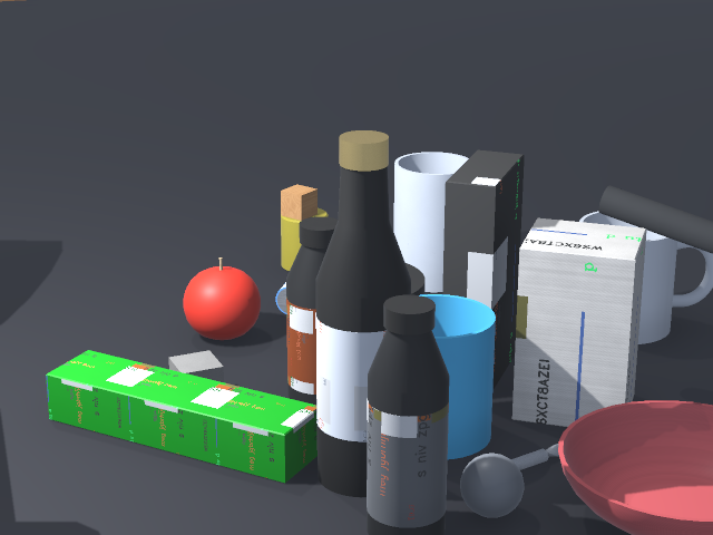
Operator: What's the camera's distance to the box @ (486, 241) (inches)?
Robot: About 41.1 in.
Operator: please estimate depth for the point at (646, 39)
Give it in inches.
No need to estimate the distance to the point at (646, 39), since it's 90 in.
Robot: Depth: 90 in.
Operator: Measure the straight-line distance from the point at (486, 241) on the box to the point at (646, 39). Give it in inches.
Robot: I get 52 in.
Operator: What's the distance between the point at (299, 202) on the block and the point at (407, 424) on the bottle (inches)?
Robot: Straight line: 18.8 in.
